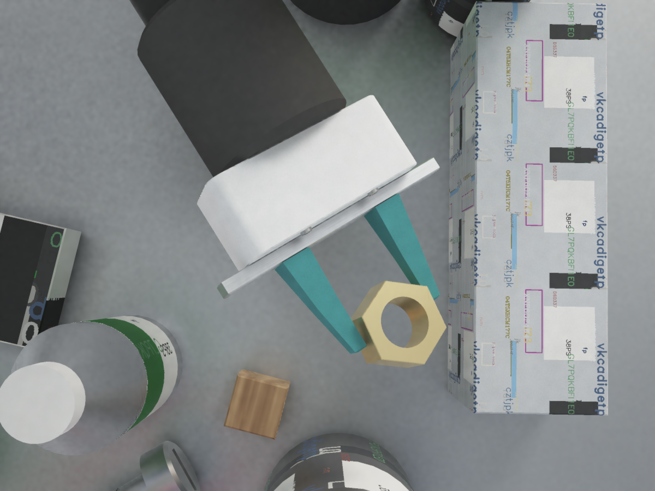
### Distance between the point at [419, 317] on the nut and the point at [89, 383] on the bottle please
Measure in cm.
around 13.9 centimeters

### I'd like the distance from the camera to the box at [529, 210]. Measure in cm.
around 36.2 centimeters

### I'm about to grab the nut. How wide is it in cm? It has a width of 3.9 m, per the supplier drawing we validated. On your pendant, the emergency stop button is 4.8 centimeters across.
I think there's been a mix-up: it looks like 3.9 centimeters, not 3.9 m.

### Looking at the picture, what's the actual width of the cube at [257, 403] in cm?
around 2.9 centimeters

